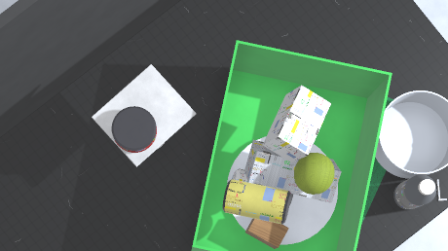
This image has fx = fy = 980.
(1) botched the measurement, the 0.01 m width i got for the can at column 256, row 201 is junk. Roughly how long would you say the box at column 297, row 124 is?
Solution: Around 0.13 m.
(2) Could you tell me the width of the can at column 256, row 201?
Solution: Around 0.06 m.
